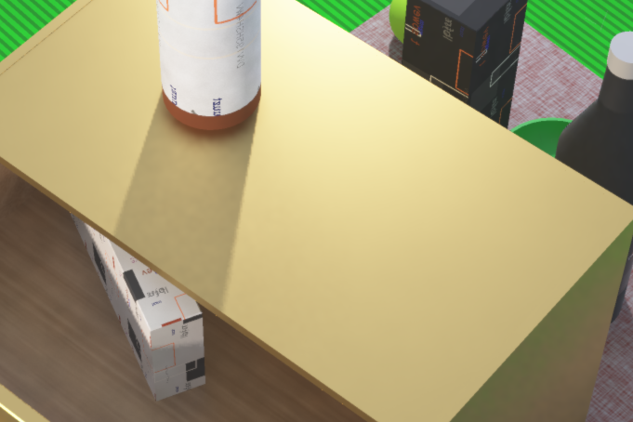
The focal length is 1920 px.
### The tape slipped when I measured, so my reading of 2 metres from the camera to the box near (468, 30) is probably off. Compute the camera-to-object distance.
1.48 metres.

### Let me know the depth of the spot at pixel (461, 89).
1.54 metres.

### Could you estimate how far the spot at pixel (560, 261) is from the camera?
1.27 metres.

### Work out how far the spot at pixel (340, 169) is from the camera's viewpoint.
1.31 metres.

